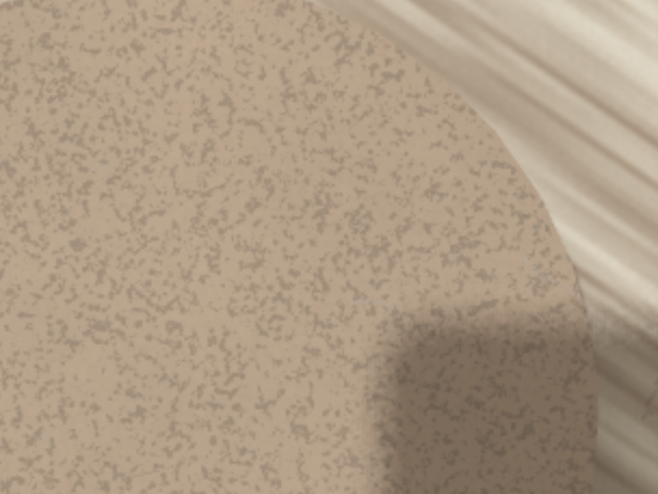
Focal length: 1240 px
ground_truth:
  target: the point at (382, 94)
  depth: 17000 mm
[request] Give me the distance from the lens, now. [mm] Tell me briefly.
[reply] Roughly 138 mm. The 17000 mm figure must have the wrong number or unit.
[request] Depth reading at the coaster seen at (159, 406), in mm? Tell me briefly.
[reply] Approximately 135 mm.
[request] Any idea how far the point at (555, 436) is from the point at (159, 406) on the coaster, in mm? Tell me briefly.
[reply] ~44 mm
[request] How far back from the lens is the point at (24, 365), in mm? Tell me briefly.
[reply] Maybe 134 mm.
